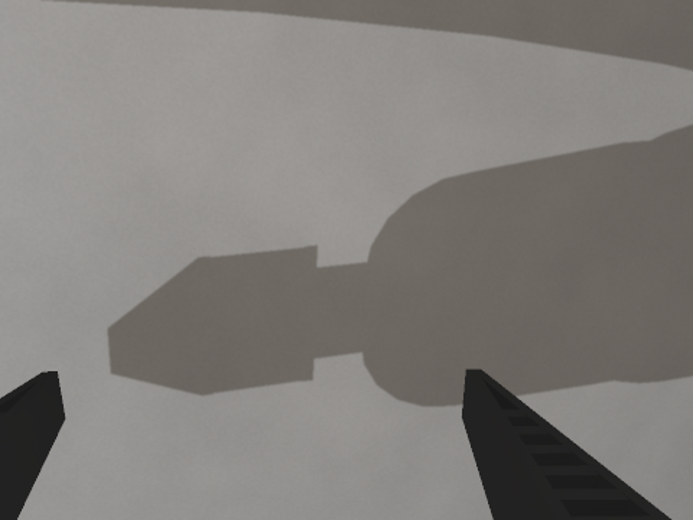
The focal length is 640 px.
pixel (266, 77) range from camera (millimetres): 136
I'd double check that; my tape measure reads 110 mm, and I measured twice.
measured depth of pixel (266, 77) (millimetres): 110
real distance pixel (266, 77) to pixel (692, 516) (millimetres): 158
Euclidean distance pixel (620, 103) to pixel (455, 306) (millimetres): 52
